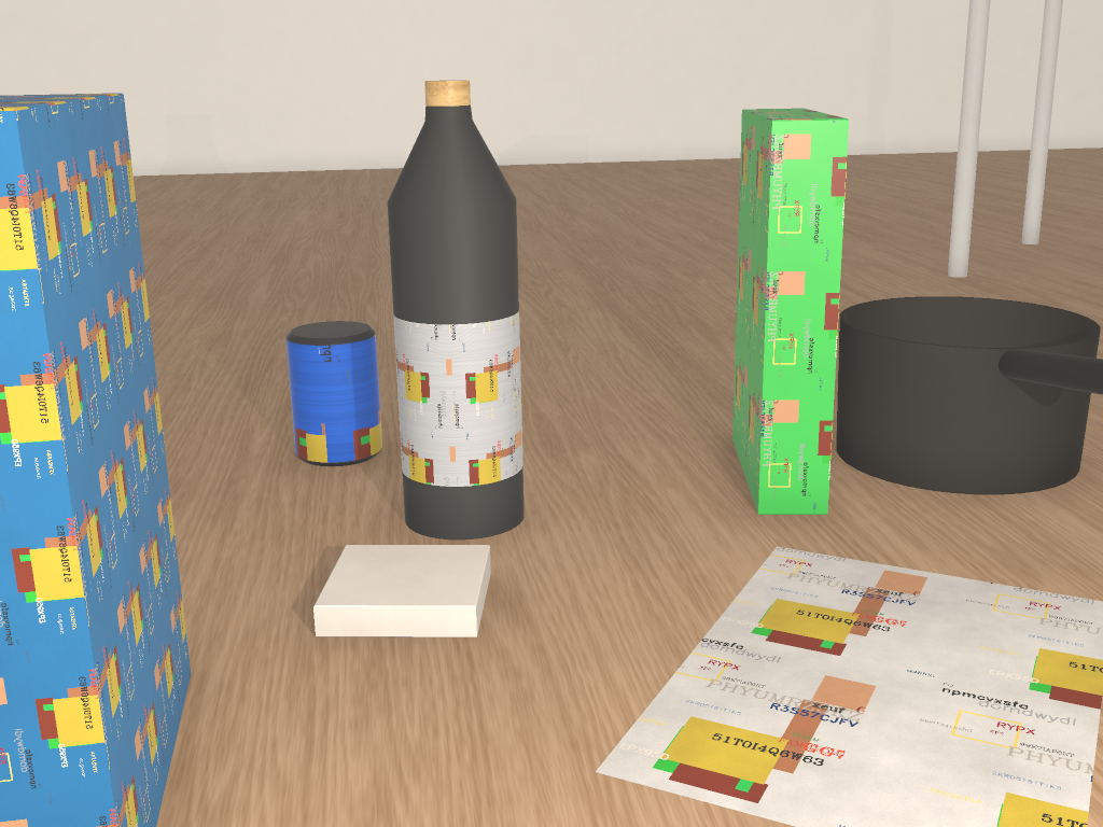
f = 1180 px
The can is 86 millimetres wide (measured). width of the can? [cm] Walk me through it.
Physical span ≈ 8.6 cm (given)
No estimate is needed, so the answer is 8.6 cm.
